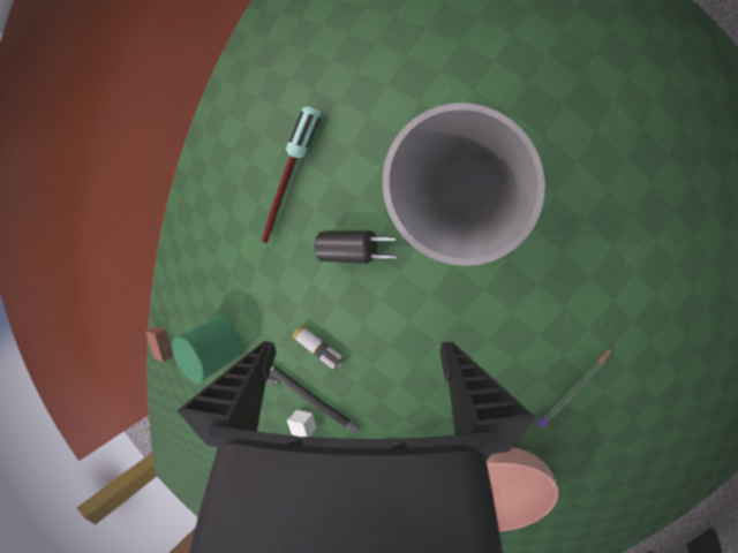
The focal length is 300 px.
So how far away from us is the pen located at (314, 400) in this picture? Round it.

29cm

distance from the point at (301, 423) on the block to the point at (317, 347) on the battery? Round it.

10cm

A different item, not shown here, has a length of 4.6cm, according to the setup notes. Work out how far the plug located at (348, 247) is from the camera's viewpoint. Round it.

21cm

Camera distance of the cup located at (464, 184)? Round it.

19cm

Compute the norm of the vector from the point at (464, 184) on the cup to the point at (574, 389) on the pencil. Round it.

18cm

